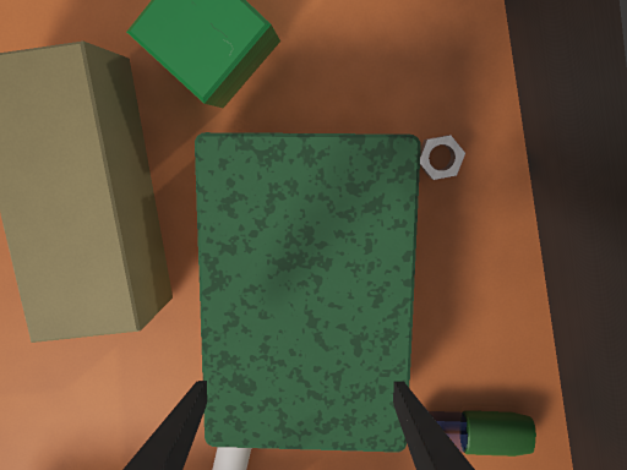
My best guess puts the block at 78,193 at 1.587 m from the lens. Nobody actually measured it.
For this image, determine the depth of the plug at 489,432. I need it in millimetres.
178 mm
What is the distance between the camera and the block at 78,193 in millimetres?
145 mm
